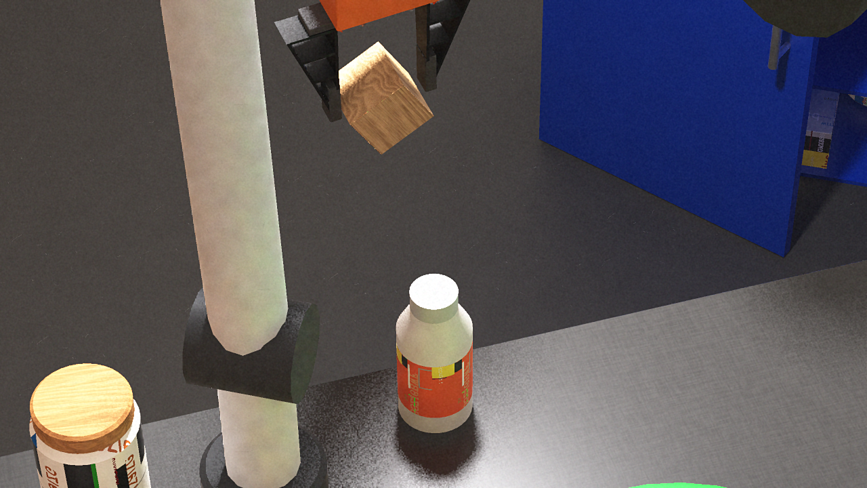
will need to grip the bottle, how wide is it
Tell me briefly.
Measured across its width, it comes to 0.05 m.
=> According to the information above, 0.05 m.
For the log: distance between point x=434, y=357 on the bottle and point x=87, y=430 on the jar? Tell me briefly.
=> 0.25 m
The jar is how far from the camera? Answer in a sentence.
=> That's 1.43 m.
